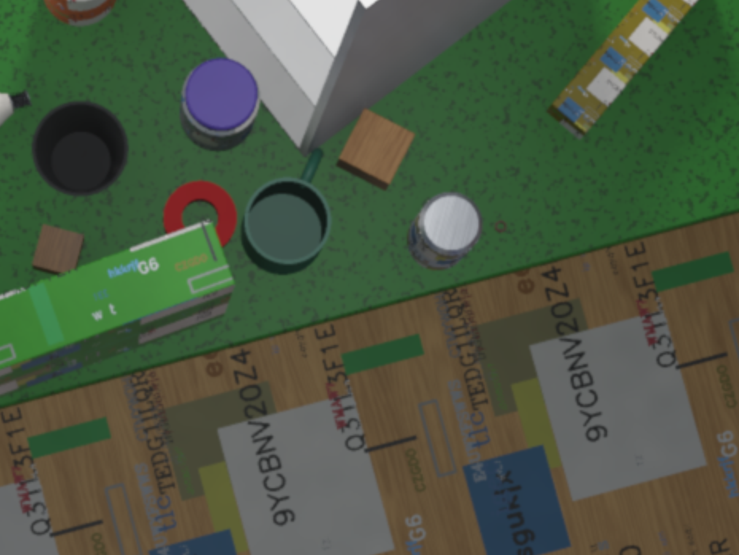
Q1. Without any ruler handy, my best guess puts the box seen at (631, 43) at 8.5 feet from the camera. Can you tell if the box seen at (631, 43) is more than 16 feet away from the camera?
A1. No

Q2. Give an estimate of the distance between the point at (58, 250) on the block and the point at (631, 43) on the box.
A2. 1.7 feet

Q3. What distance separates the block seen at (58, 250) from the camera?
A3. 9.9 feet

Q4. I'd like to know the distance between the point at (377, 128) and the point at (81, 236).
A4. 0.9 feet

